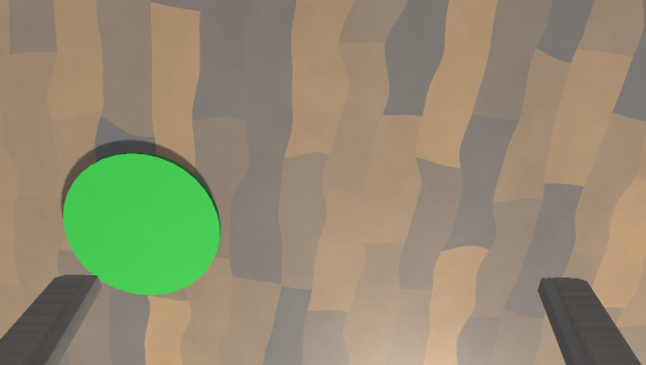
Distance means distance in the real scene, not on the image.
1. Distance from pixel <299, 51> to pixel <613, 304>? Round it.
roughly 0.25 m
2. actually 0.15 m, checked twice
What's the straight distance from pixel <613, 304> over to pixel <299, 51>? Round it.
It comes to 0.15 m.
